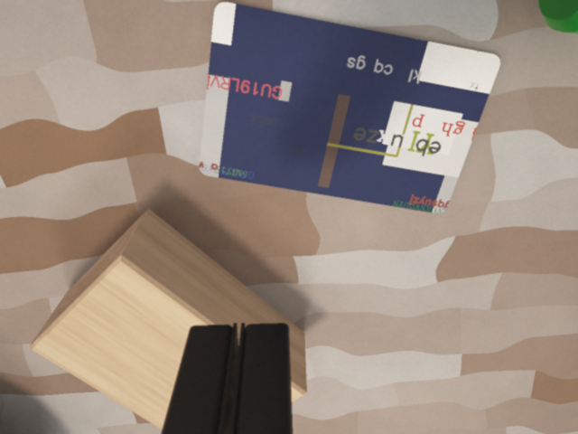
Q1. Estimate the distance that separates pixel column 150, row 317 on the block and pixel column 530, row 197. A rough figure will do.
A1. about 13 centimetres

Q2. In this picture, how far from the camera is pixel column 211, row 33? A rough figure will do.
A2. about 14 centimetres

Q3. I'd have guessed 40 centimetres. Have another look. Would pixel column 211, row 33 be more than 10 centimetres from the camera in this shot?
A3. yes

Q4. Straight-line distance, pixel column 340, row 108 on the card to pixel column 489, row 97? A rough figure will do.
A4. about 5 centimetres

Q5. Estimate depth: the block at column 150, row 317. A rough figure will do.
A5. about 15 centimetres

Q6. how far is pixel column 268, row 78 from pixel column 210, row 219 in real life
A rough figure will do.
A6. about 5 centimetres

